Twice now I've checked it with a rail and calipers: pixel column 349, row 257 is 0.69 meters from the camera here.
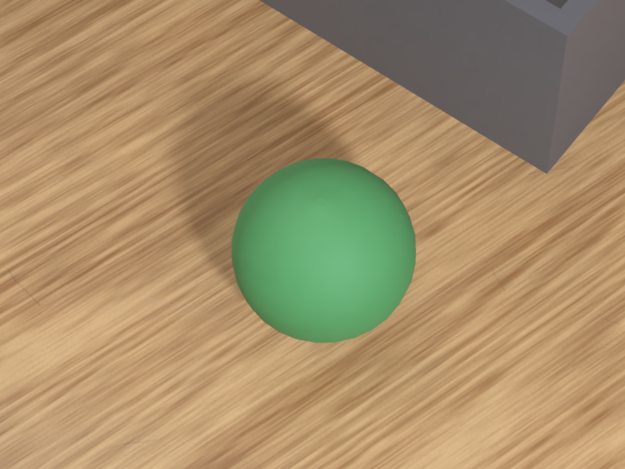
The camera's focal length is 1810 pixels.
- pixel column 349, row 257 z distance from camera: 0.69 meters
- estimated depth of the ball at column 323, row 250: 0.69 meters
